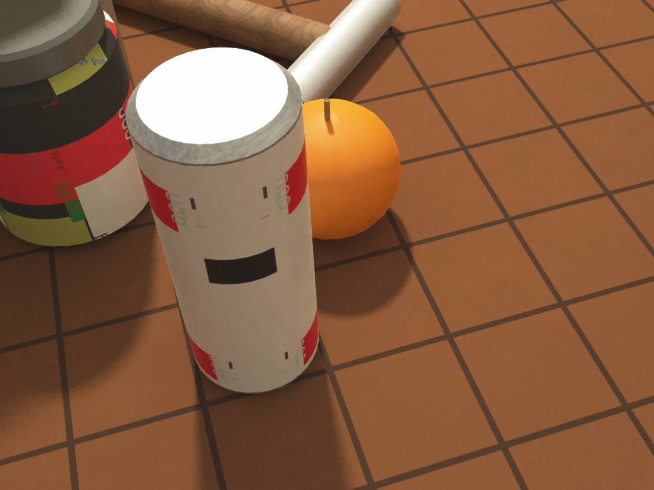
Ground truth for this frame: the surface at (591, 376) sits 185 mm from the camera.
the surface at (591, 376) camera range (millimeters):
185
